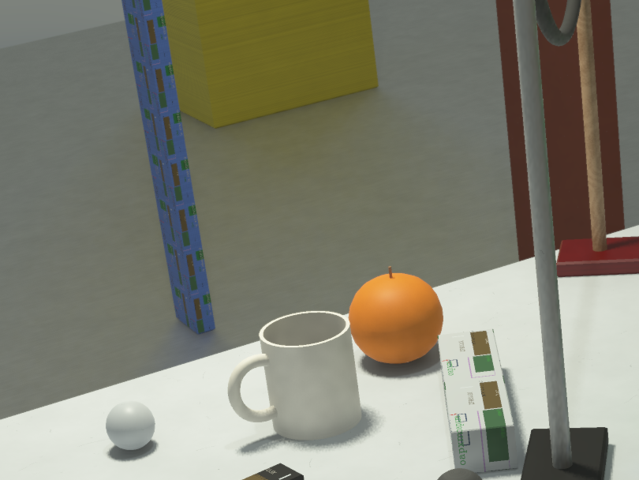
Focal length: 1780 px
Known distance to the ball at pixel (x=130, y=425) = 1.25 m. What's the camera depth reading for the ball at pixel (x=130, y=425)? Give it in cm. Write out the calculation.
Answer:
Distance = 125.0 cm, as given
Answer: 125.0 cm
